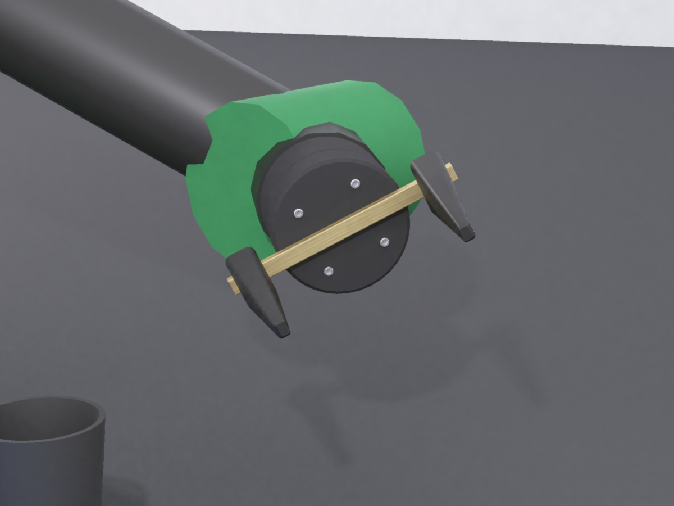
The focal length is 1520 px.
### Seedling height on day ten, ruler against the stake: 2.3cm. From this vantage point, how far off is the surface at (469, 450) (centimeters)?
100.4cm

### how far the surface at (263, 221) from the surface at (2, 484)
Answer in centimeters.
22.1cm

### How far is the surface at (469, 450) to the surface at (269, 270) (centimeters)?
26.1cm

